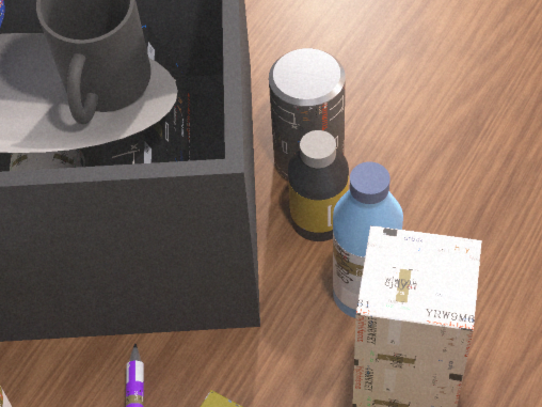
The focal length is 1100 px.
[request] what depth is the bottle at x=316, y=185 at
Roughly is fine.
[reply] ~93 centimetres
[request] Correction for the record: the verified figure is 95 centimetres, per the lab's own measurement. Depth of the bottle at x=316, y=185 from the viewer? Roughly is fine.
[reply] 95 centimetres
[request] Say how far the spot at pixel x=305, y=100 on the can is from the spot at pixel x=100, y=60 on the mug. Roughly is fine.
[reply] ~18 centimetres
